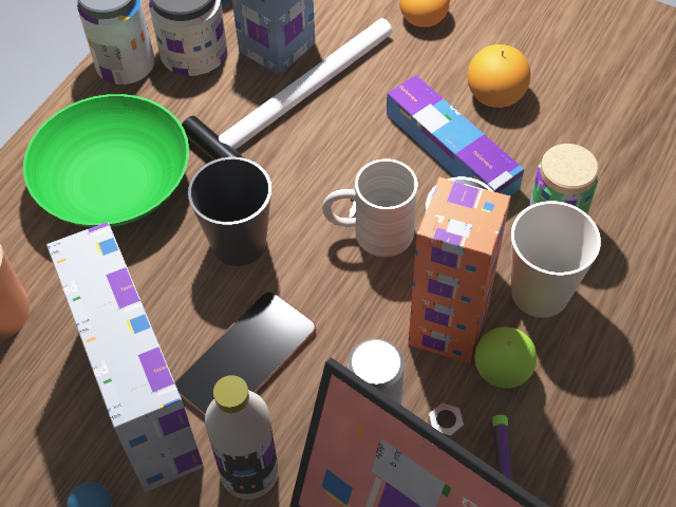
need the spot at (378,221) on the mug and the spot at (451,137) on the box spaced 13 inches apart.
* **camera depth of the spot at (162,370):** 38 inches.
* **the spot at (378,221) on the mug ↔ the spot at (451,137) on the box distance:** 7 inches.
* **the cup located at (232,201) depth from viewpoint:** 48 inches.
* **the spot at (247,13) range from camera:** 52 inches.
